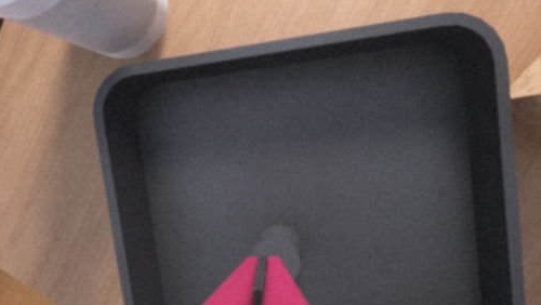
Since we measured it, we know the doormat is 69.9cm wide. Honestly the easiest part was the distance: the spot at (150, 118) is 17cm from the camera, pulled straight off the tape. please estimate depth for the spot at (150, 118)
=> 17cm
